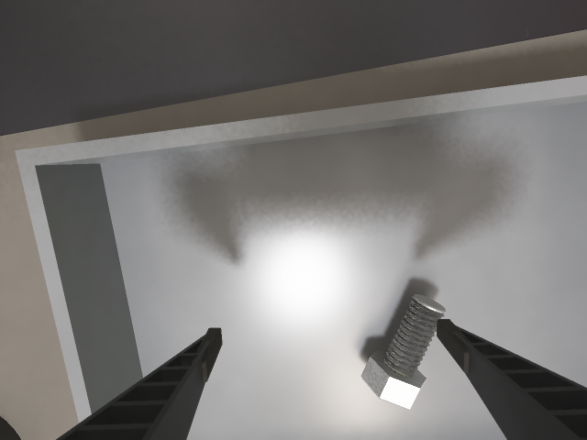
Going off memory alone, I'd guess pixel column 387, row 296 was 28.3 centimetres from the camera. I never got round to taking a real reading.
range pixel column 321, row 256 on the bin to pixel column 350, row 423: 11.5 centimetres
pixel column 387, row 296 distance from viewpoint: 23.2 centimetres
